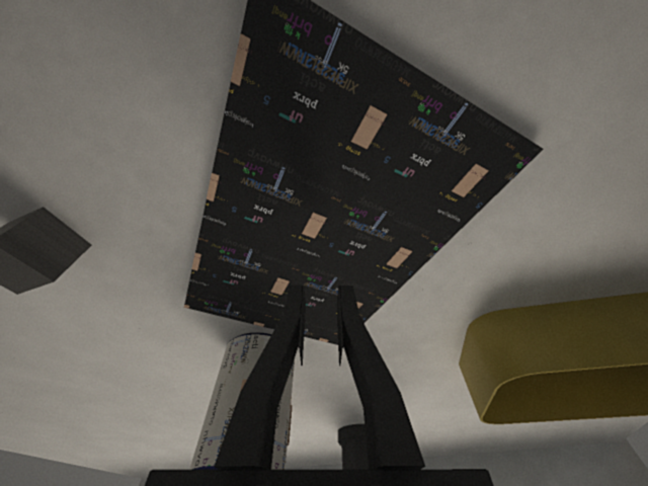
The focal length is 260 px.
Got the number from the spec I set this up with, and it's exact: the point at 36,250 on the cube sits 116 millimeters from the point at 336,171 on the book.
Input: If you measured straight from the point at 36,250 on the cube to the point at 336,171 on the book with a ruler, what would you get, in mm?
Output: 116 millimeters.
